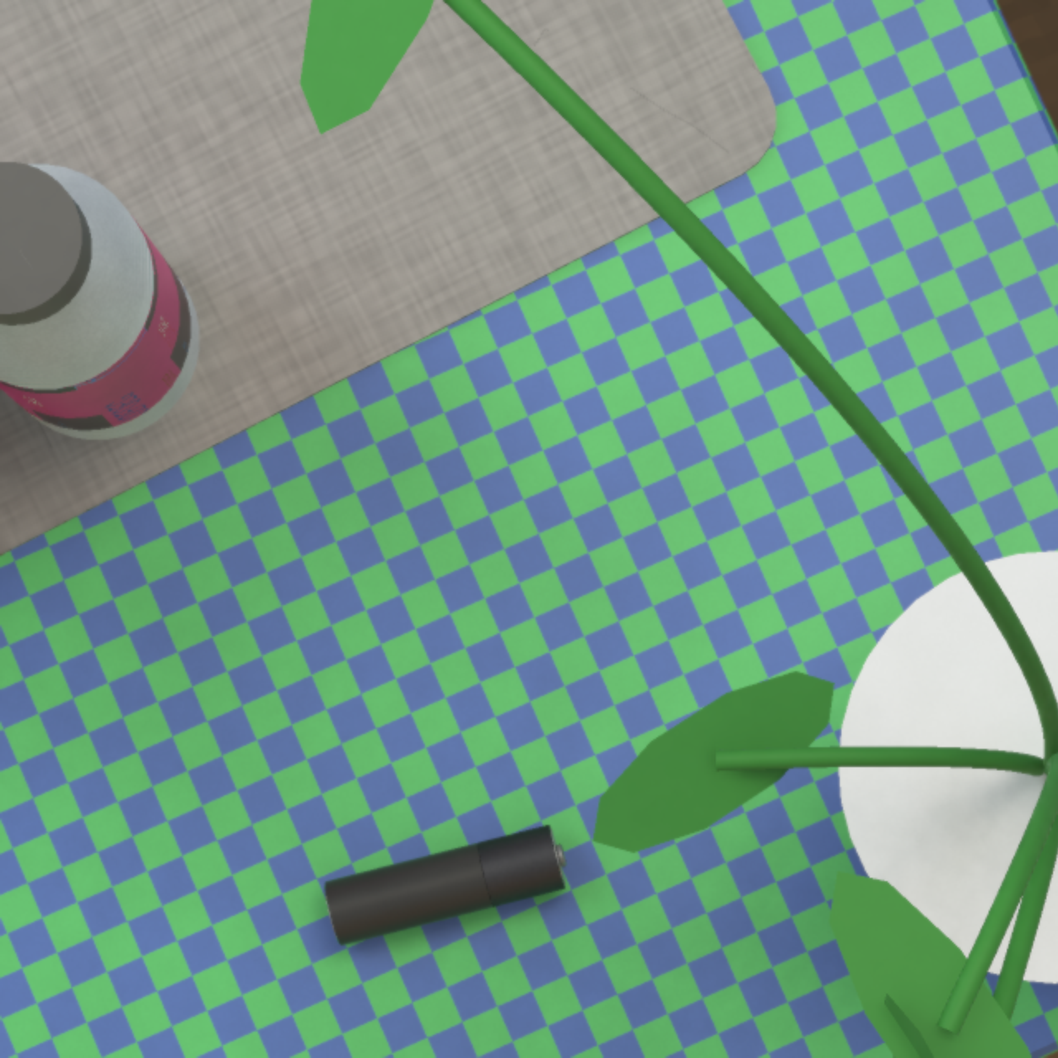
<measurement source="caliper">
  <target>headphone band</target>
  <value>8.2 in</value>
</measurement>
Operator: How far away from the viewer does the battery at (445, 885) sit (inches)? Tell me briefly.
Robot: 39.2 in or so.
